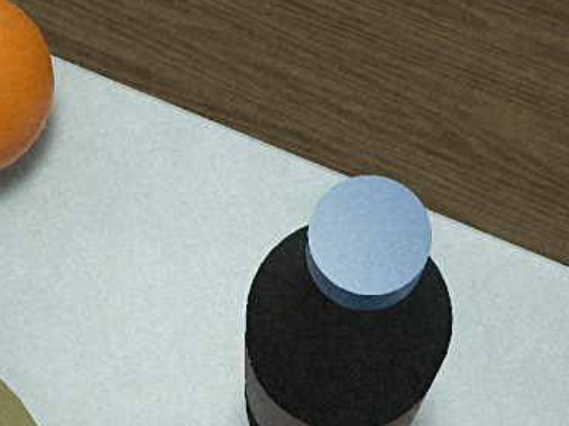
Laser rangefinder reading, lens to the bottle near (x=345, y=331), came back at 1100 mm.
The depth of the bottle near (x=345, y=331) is 1100 mm.
